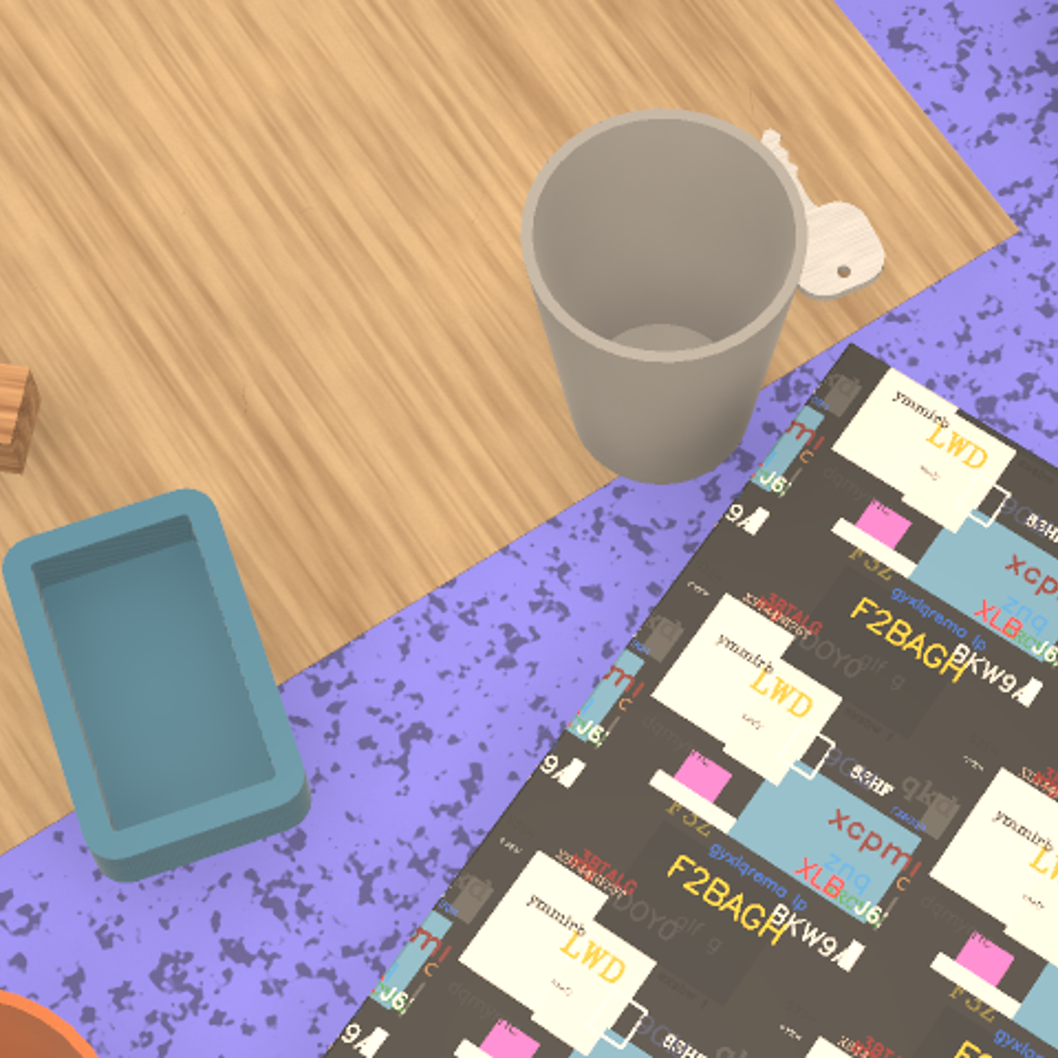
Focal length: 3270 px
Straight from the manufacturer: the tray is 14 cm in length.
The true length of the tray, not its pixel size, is 14 cm.
